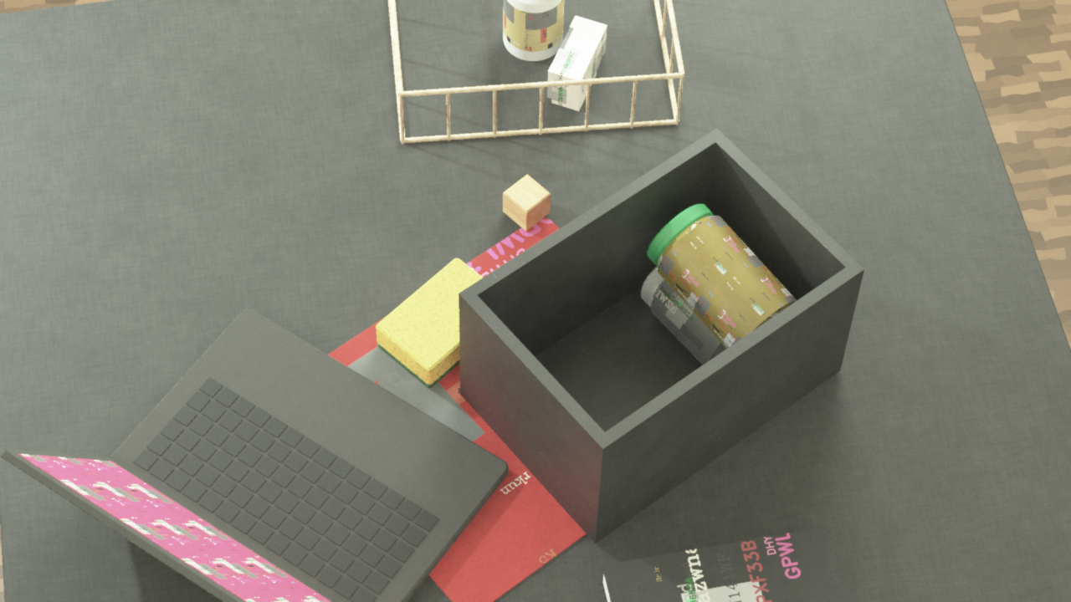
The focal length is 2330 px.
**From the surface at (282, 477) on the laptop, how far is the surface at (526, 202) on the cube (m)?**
0.37 m.

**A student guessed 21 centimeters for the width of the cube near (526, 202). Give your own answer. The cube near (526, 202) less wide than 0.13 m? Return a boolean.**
True

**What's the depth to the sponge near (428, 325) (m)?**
2.19 m.

